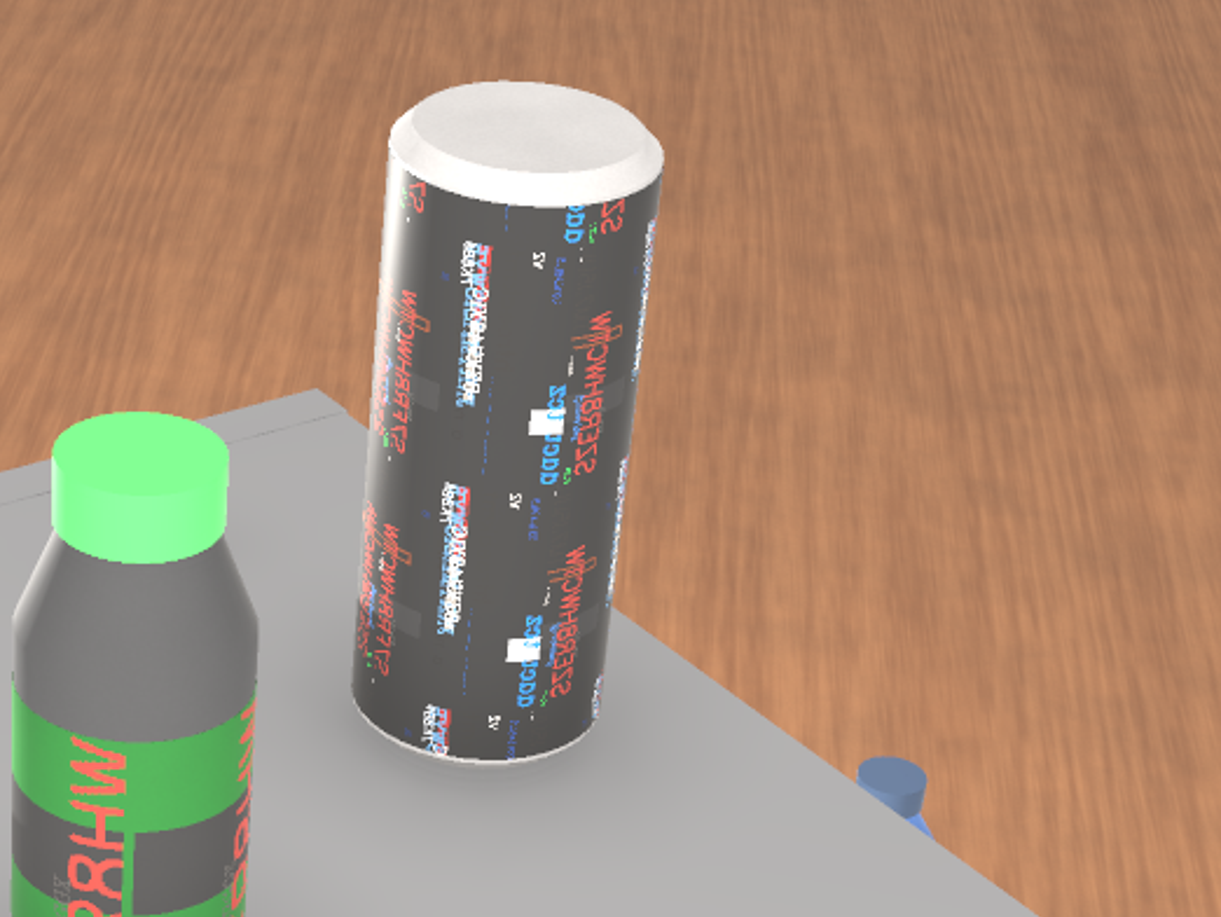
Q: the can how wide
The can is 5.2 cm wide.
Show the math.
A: Real size = 5.2 cm (given)
Answer: 5.2 cm
